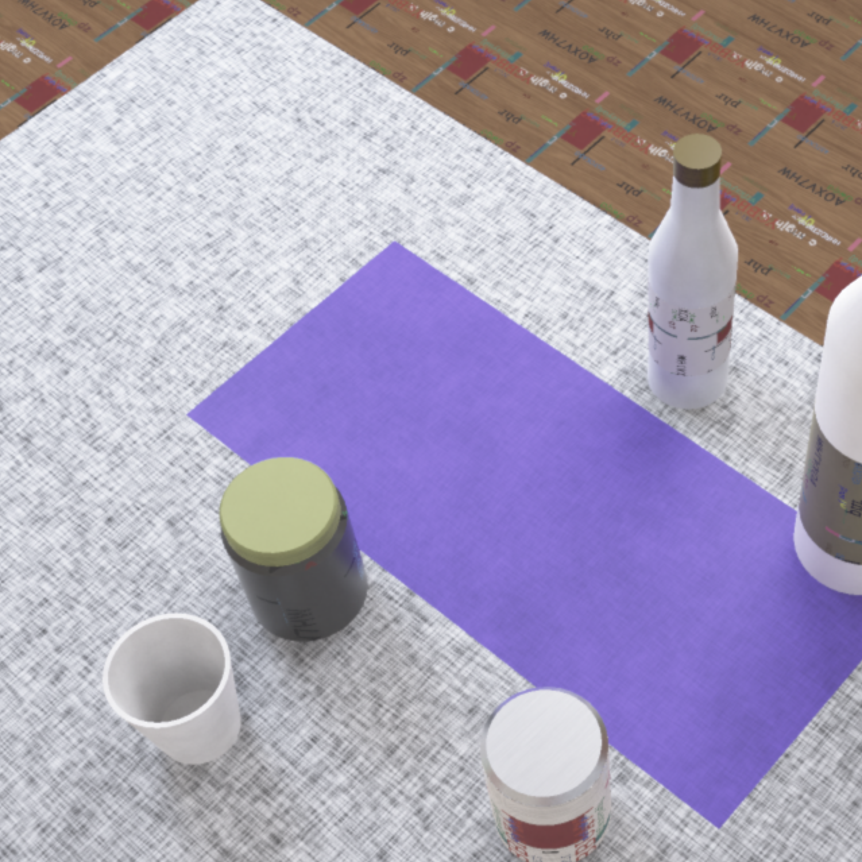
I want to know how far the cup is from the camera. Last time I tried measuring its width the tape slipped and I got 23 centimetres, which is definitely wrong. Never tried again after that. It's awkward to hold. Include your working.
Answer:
Actual size: about 9.6 cm
Edge pixels: (127, 631), (235, 739)
Size in pixels = sqrt((235 - 127)^2 + (739 - 631)^2) = 153 px
Focal length: about 1570 px
Distance from the camera = focal length * actual size / size in pixels = 1570 * 9.6 / 153 = 98.5 cm
